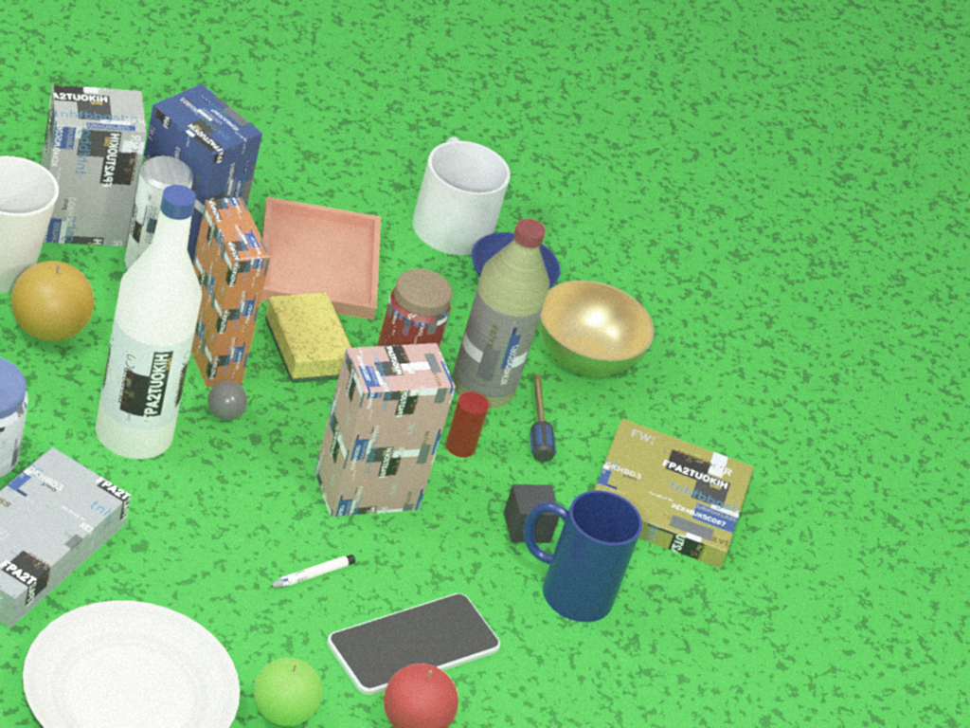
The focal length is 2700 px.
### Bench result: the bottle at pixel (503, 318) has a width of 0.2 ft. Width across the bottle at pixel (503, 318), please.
0.2 ft

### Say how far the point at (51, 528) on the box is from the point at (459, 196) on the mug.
1.9 ft

